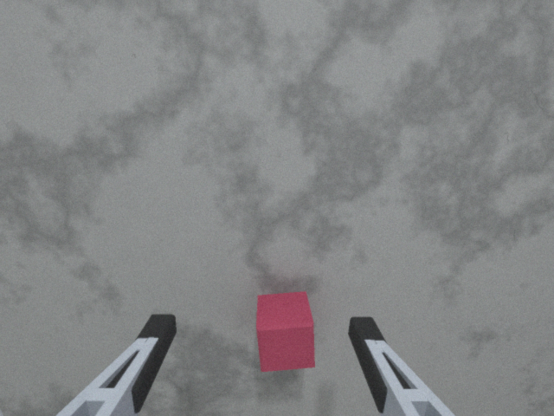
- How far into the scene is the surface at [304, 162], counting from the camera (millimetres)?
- 133 millimeters
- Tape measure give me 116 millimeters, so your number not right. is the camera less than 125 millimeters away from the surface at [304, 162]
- Yes
